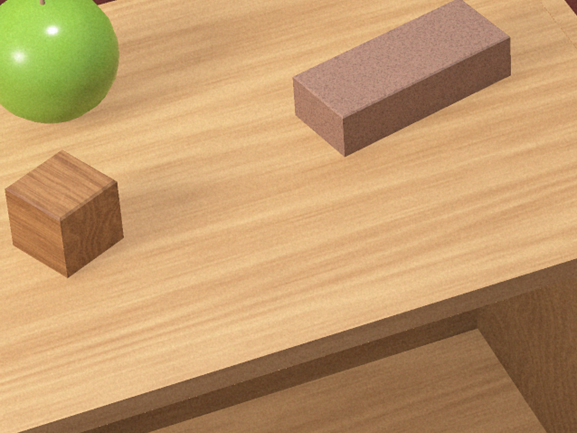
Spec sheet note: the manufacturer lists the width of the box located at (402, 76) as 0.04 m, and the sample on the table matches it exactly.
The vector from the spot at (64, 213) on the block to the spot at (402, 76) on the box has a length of 0.16 m.
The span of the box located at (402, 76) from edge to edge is 0.04 m.
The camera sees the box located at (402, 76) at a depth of 1.28 m.
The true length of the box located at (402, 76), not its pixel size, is 0.09 m.
